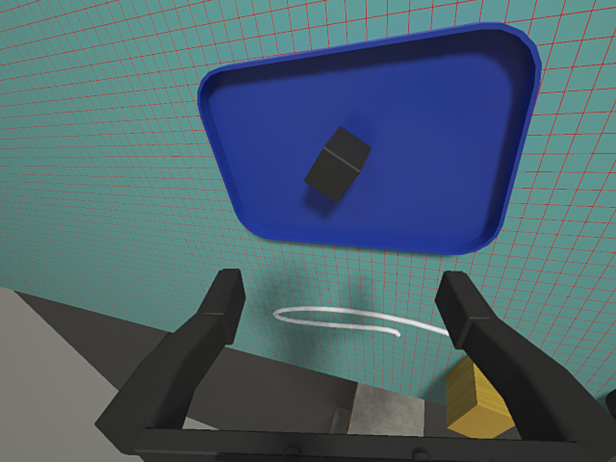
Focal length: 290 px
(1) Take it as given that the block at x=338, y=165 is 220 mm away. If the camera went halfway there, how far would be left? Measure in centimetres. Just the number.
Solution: 11
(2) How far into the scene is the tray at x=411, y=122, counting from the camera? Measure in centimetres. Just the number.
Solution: 23.3
